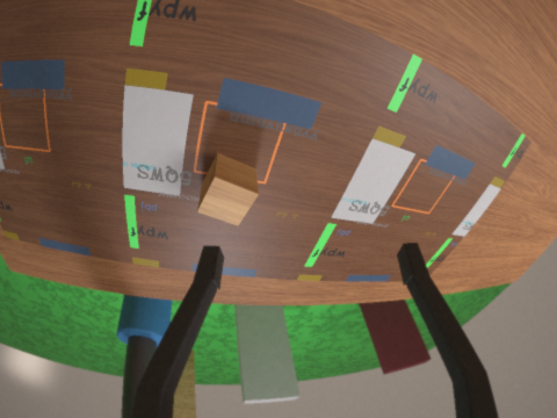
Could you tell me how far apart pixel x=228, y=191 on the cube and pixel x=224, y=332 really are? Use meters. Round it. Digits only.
2.47

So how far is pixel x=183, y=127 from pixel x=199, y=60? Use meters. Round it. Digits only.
0.05

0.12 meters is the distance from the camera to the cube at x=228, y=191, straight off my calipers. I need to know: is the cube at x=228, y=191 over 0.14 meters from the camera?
No.

